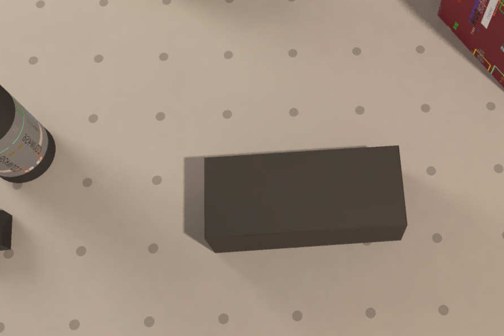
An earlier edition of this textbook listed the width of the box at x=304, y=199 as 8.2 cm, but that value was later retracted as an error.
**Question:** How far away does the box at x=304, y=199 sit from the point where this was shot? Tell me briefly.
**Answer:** Maybe 44.8 cm.

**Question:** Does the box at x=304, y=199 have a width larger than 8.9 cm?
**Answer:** No

